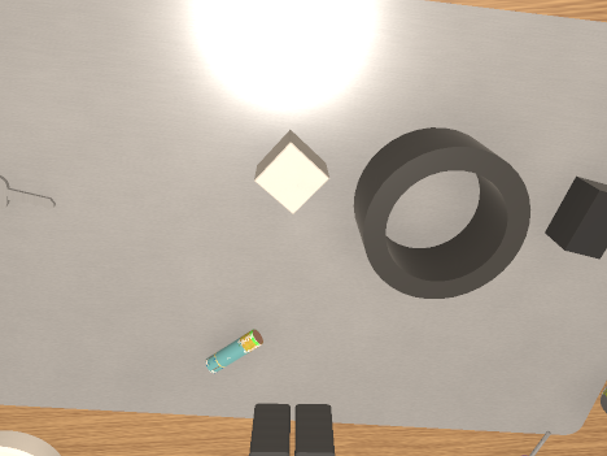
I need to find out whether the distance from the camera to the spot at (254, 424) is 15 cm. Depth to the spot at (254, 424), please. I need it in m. 0.114
